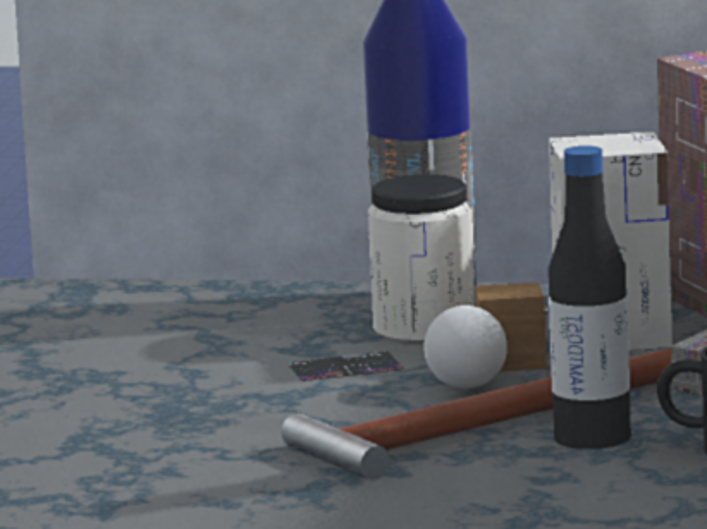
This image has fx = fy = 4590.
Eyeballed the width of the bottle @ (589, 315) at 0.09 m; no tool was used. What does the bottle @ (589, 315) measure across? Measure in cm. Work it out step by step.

Distance from the camera ≈ 352.0 cm
Edges: (549, 299), (624, 296)
Apparent span = √((624 − 549)² + (299 − 296)²) = 75 px
Real span = distance from the camera × apparent span ÷ focal length = 352.0 × 75 ÷ 4590 = 5.8 cm
